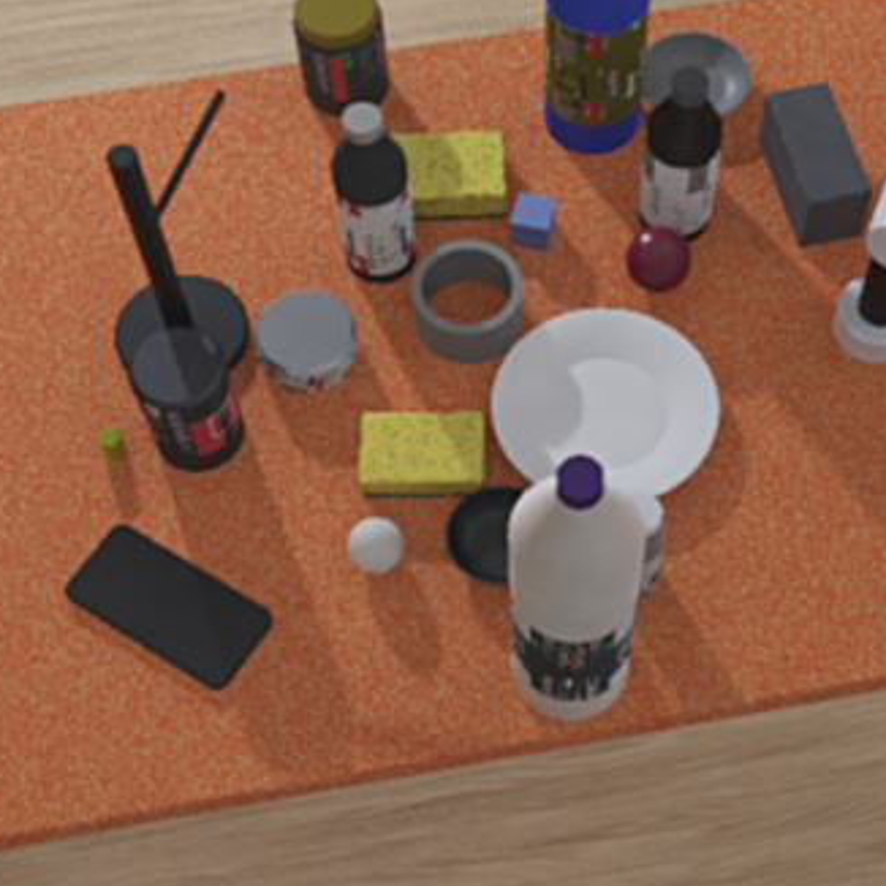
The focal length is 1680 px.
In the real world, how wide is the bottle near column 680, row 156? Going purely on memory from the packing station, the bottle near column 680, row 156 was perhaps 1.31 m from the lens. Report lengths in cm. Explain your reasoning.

Distance from the camera ≈ 136.3 cm
Endpoints: (644, 148), (717, 157)
Size in pixels = √((717 − 644)² + (157 − 148)²) = 74 px
Physical size = distance from the camera × size in pixels ÷ focal length = 136.3 × 74 ÷ 1680 = 6.0 cm
